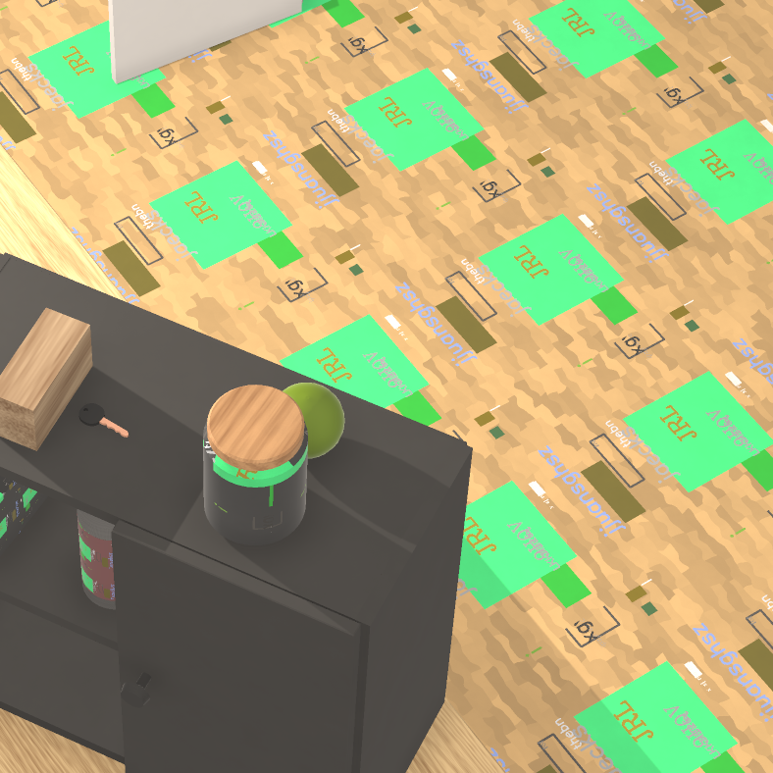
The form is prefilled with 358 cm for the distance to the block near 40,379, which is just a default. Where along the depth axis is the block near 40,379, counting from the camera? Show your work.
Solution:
Actual span: about 12.1 cm
Opposite edges: (2, 436), (78, 321)
Apparent span = sqrt((78 - 2)^2 + (436 - 321)^2) = 138 px
Focal length: about 2970 px
Depth = focal length * actual span / apparent span = 2970 * 12.1 / 138 = 260.4 cm
